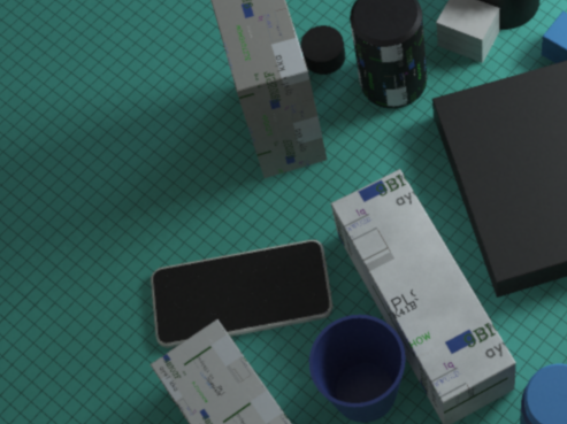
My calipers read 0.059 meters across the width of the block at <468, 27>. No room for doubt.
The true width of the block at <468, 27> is 0.059 meters.
